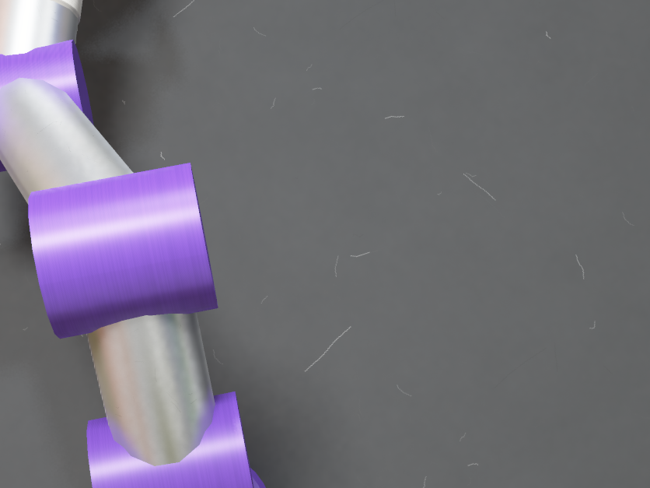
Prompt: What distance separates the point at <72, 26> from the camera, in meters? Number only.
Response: 0.938

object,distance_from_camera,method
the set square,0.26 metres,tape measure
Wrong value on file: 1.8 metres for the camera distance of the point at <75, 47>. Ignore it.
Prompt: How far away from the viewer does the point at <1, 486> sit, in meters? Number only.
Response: 0.942

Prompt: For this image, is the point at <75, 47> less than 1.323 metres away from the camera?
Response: yes

